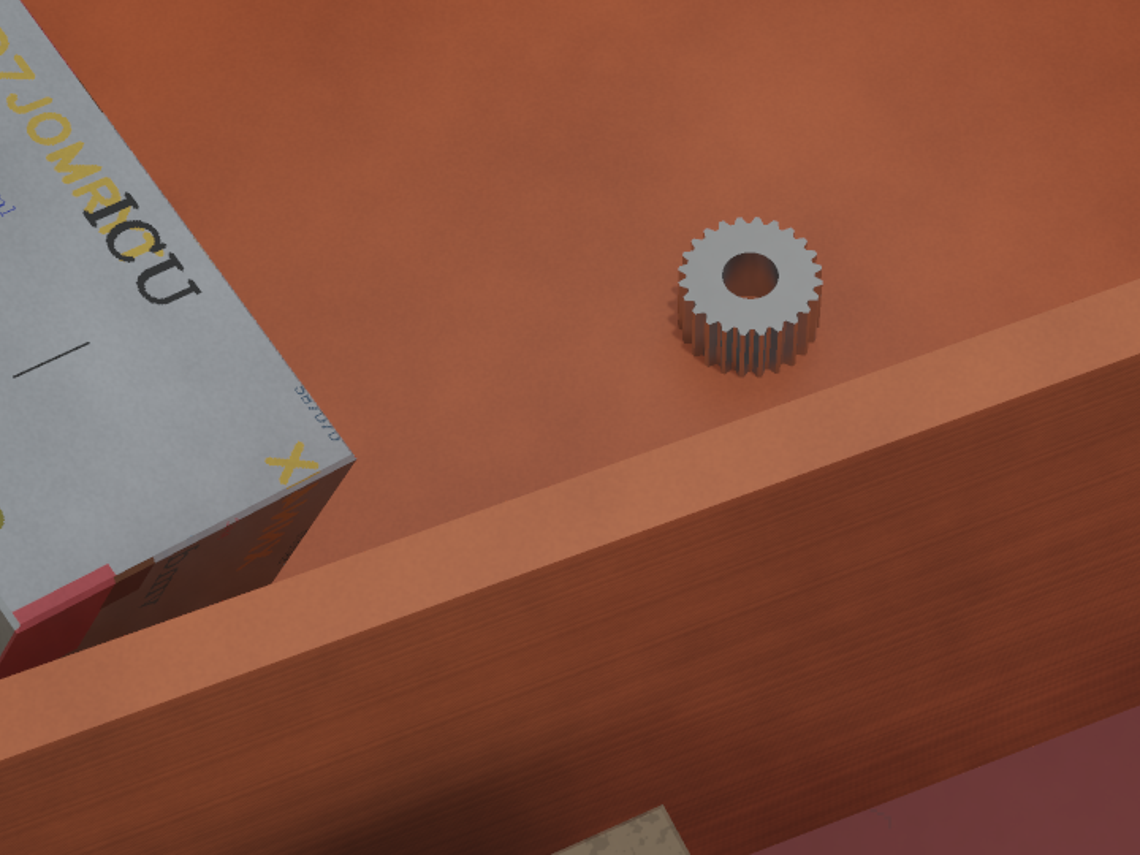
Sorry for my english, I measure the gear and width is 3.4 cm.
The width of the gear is 3.4 cm.
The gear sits 81.6 cm from the camera.
